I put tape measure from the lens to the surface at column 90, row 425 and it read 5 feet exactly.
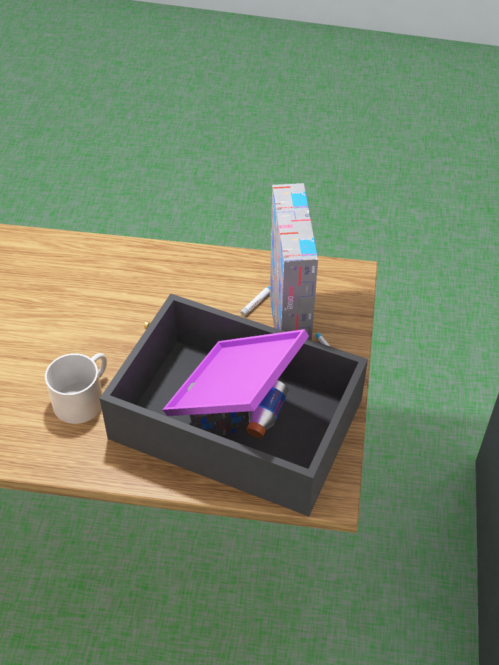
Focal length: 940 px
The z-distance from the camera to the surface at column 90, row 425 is 5 feet.
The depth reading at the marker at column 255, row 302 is 6 feet.
